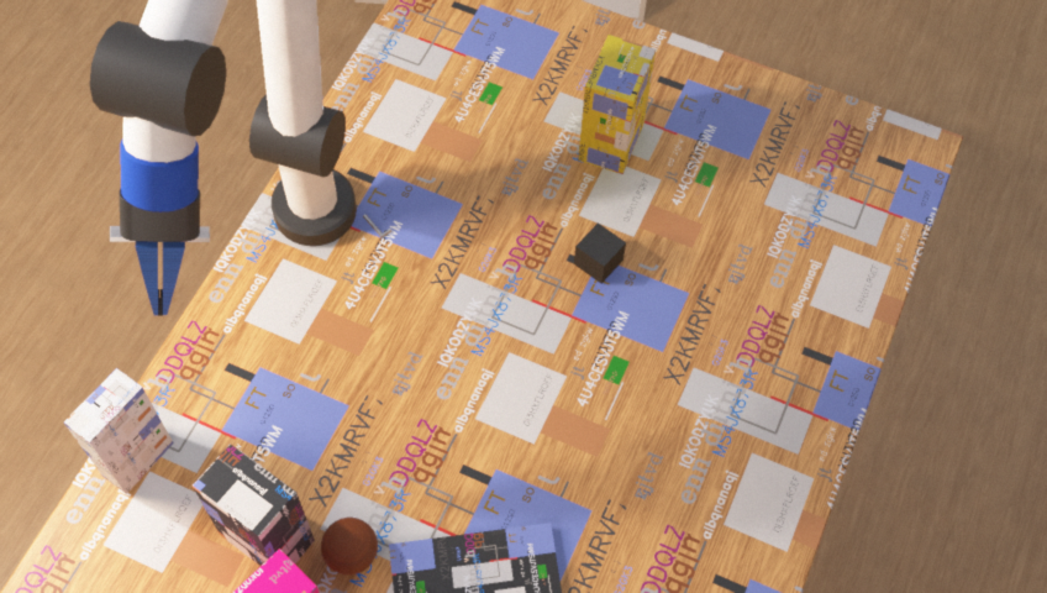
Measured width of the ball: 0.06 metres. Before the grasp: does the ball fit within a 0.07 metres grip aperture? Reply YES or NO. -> YES.
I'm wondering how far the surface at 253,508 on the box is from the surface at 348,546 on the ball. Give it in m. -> 0.13 metres.
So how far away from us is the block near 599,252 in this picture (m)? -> 1.63 metres.
